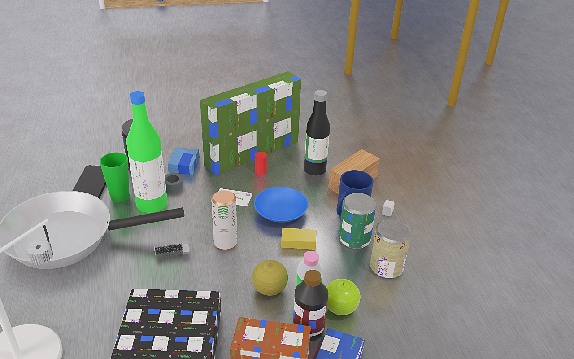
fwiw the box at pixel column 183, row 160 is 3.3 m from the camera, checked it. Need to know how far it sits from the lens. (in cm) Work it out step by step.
Distance ≈ 330.0 cm (from the question)
Answer: 330.0 cm
